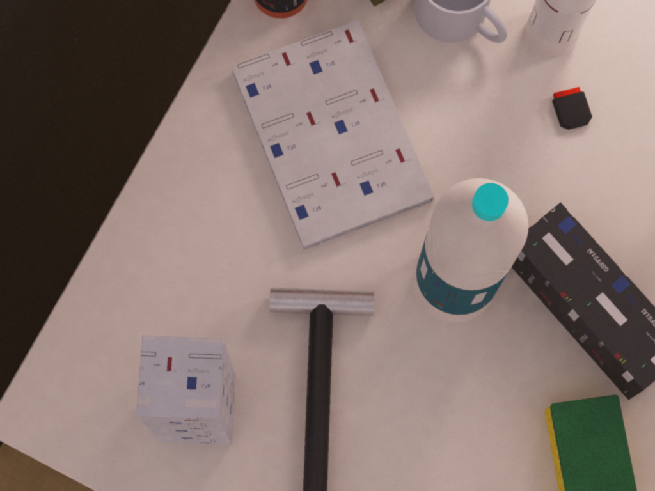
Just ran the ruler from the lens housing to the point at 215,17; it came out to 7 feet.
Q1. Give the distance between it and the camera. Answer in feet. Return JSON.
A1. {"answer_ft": 7}

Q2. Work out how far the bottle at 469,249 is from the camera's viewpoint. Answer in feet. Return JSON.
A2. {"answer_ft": 4}

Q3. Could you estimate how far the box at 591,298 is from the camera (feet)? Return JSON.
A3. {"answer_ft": 5}

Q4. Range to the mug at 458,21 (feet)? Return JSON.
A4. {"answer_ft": 5}

